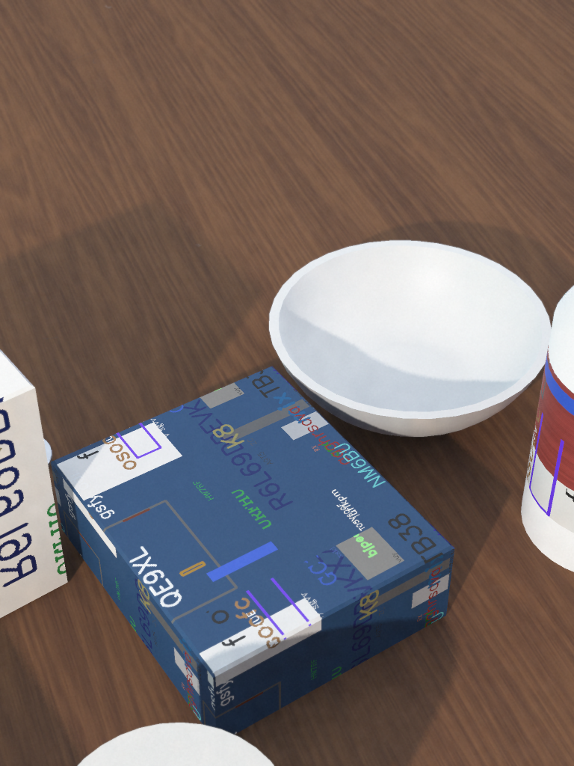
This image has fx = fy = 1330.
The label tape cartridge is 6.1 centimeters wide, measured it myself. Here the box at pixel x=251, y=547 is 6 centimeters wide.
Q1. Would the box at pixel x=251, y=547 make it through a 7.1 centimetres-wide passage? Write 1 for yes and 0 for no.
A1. 1

